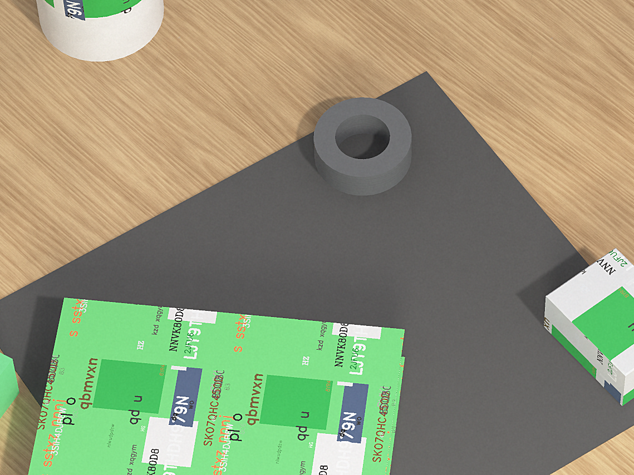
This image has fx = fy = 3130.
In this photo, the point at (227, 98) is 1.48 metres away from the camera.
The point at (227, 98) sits 1.48 metres from the camera.
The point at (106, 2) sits 1.46 metres from the camera.
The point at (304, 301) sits 1.41 metres from the camera.
